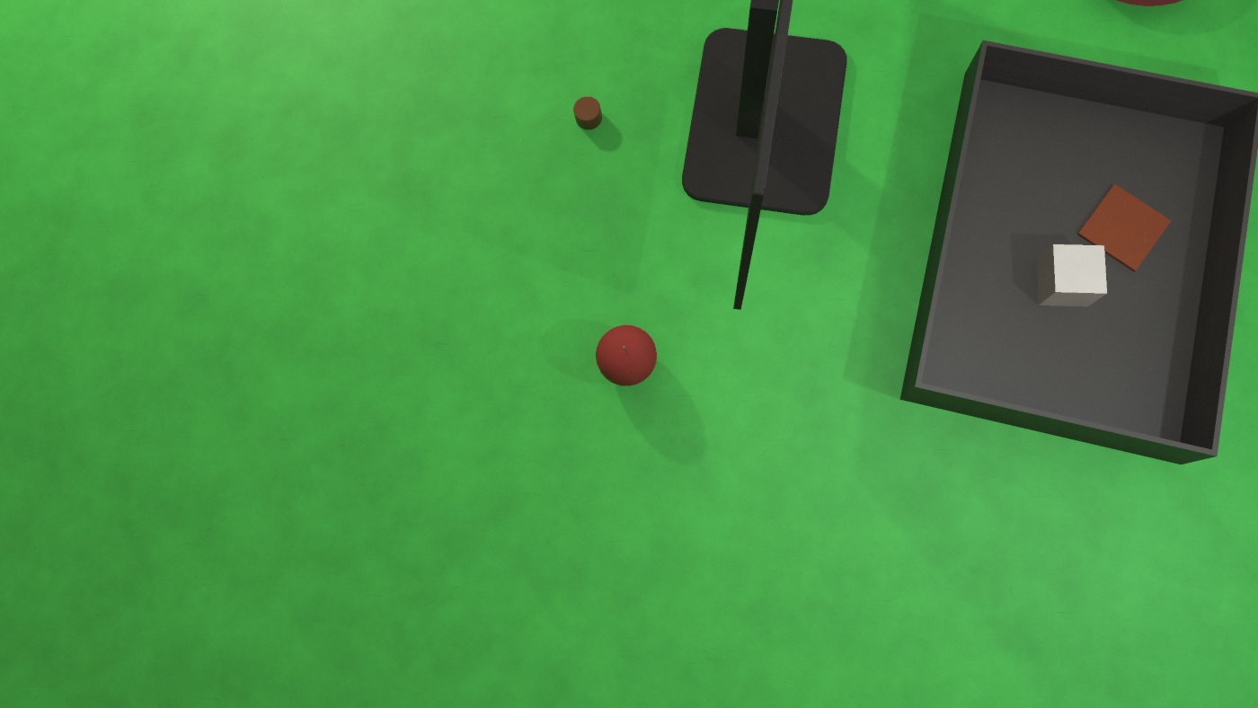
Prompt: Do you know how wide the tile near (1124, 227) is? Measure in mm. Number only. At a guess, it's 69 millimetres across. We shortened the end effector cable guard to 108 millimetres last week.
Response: 74

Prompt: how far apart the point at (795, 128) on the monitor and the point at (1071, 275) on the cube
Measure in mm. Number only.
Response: 344

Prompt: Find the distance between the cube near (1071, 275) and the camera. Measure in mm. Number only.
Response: 1063

